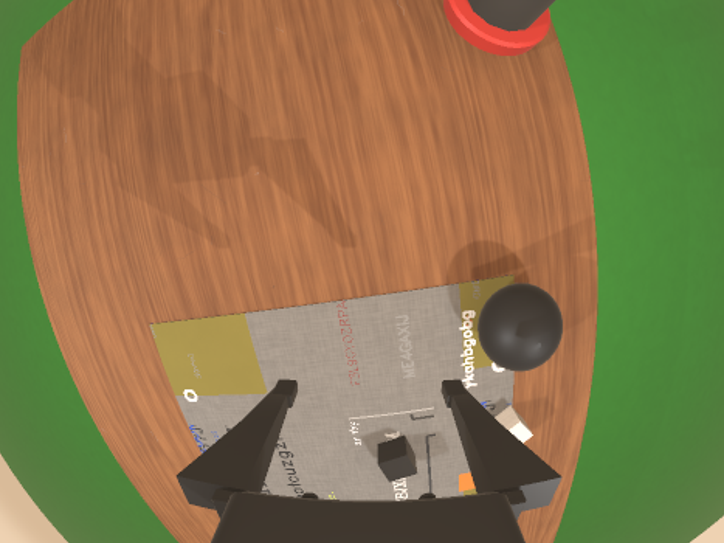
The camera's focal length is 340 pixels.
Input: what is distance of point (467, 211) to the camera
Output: Approximately 248 mm
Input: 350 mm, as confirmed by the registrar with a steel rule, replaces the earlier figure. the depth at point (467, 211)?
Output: 350 mm
